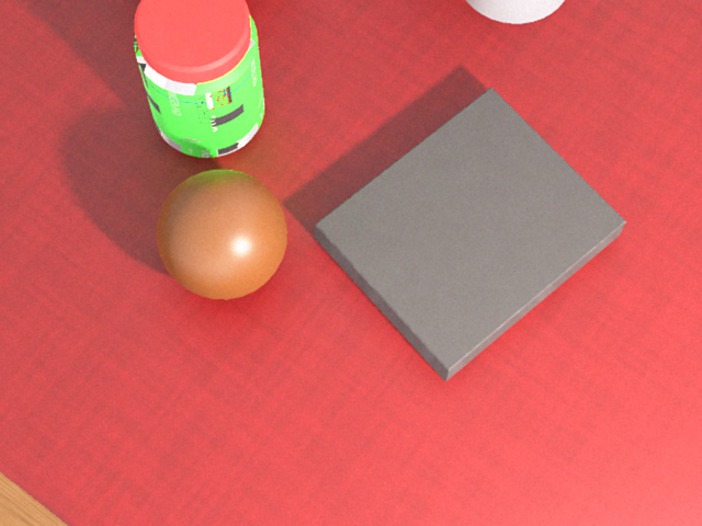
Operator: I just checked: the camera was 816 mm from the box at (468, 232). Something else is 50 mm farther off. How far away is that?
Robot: It works out to 866 mm.
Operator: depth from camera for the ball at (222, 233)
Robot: The camera is 758 mm from the ball at (222, 233).
